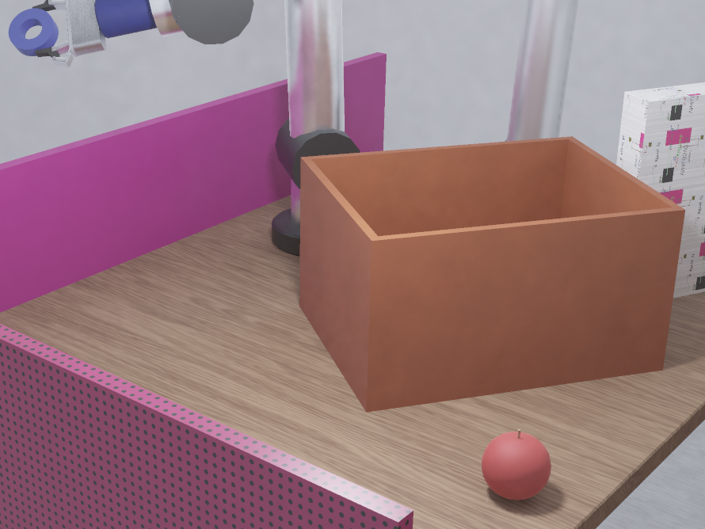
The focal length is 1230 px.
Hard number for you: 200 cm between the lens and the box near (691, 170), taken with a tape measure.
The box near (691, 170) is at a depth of 200 cm.
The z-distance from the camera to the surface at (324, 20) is 207.7 cm.
